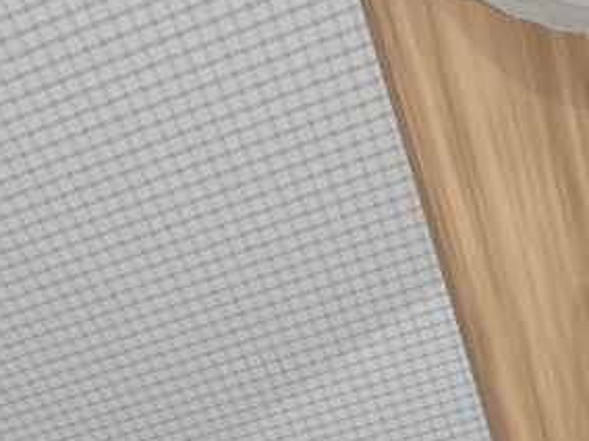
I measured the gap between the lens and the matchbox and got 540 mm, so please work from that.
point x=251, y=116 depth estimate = 966 mm
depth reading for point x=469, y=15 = 142 mm
